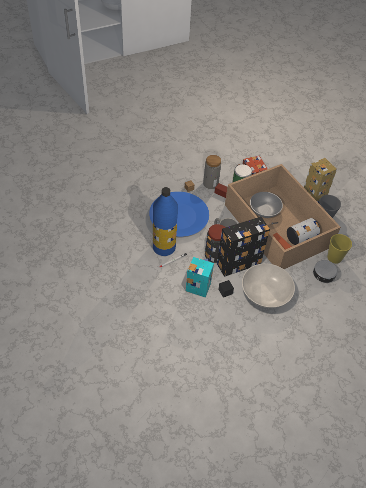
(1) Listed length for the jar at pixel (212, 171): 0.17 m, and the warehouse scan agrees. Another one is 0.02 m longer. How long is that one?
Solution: 0.19 m.
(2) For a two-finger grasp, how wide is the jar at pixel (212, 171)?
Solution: About 0.07 m.
